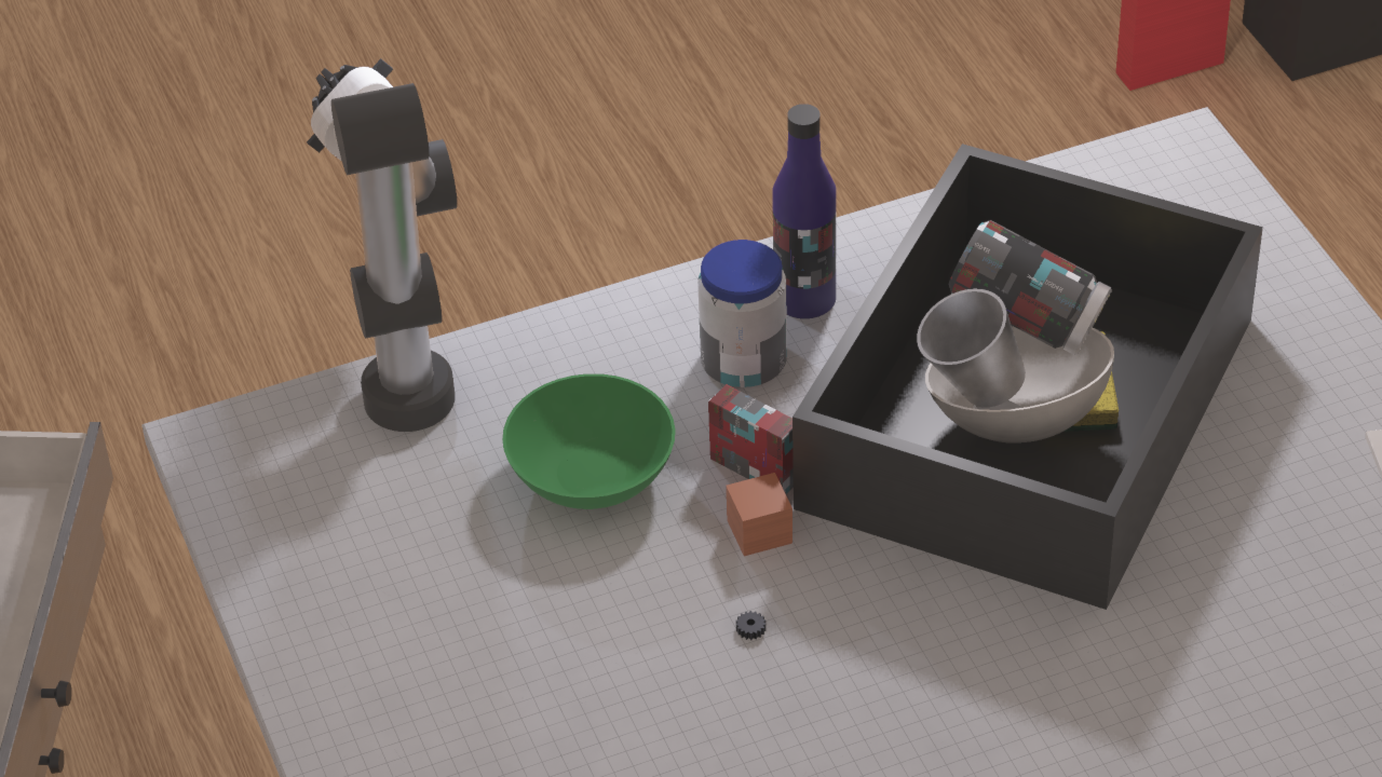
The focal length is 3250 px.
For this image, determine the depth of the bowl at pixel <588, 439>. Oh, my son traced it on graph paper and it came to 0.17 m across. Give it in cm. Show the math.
Actual size = 17.0 cm (given)
Edge pixels: (535, 491), (642, 384)
Size in pixels = √((642 − 535)² + (491 − 384)²) = 151 px
Depth = focal length × actual size ÷ size in pixels = 3250 × 17.0 ÷ 151 = 365.9 cm
